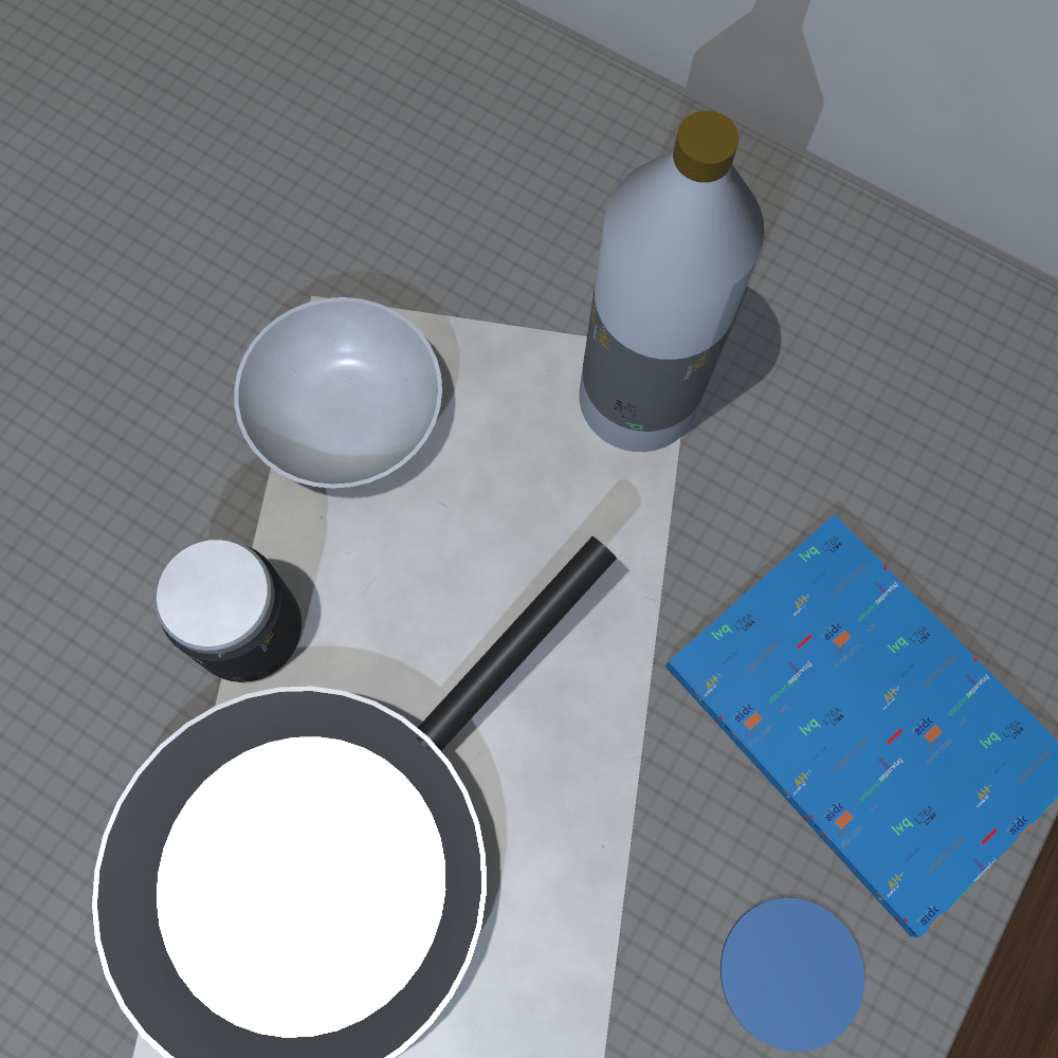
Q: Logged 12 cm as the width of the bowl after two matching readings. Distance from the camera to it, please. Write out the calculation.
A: Physical size = 12.0 cm (as stated)
Endpoints: (234, 392), (441, 392)
Size in the image = 441 - 234 = 207 px
Focal length ≈ 1170 px
Distance = focal length · physical size / size in the image = 1170 · 12.0 / 207 = 67.8 cm
